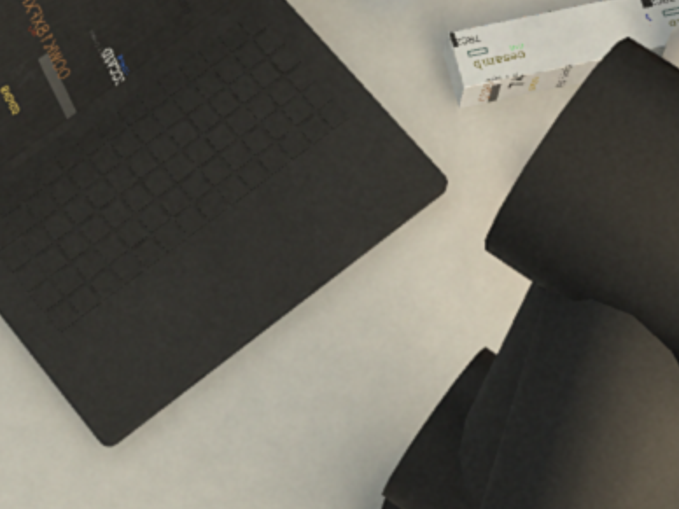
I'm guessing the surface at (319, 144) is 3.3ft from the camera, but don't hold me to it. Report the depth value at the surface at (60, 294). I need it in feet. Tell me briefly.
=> The surface at (60, 294) sits 4.3ft from the camera.
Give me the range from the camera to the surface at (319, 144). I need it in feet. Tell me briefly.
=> The surface at (319, 144) sits 4.5ft from the camera.
